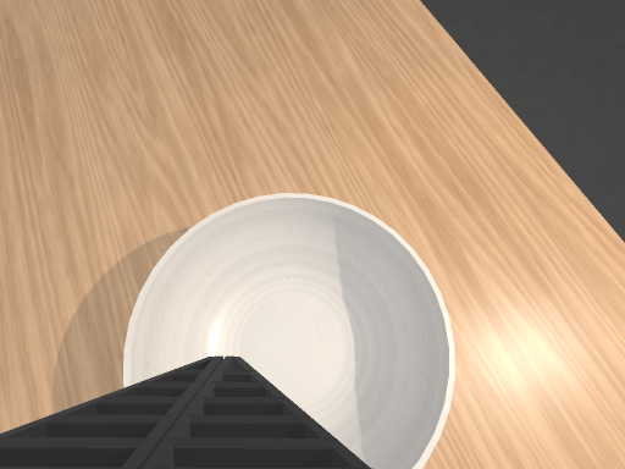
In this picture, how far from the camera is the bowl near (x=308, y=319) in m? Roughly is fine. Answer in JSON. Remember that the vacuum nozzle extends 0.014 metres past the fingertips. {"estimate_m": 0.23}
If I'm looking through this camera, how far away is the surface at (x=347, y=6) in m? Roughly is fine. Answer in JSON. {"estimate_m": 0.36}
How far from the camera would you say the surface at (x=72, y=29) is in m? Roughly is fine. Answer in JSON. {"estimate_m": 0.32}
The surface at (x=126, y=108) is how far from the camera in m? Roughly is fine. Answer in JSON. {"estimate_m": 0.29}
